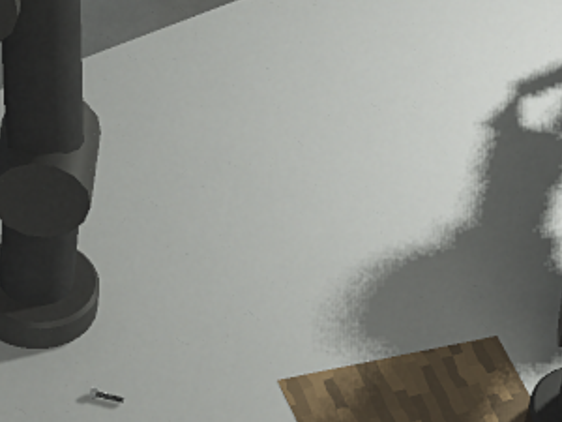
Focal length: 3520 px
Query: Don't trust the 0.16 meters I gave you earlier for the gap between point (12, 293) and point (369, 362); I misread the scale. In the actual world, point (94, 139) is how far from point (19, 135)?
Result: Estimated: 0.09 meters.
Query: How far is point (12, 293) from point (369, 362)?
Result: approx 0.34 meters
